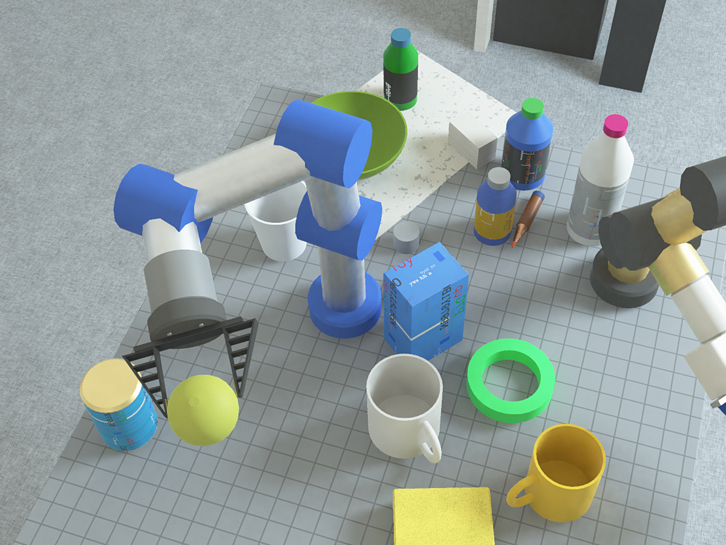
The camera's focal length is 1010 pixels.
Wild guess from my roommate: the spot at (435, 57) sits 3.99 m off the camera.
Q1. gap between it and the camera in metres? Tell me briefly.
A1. Depth: 2.99 m.

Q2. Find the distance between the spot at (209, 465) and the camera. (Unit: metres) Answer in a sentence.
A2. I'd say 1.26 m.

